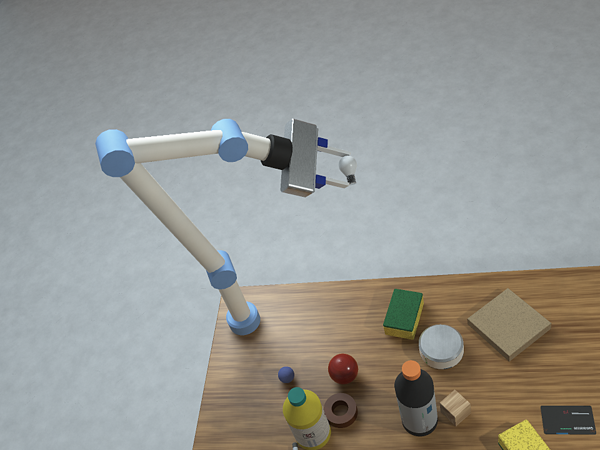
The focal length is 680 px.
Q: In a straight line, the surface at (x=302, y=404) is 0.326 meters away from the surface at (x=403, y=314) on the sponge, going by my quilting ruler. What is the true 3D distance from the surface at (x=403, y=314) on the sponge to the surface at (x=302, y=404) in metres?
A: 0.326 meters
